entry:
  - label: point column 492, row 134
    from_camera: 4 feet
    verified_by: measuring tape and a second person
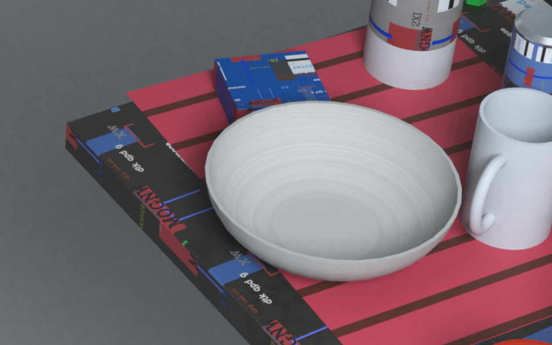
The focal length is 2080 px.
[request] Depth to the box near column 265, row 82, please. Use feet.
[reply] The depth is 4.4 feet.
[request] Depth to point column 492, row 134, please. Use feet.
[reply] It's 4 feet away.
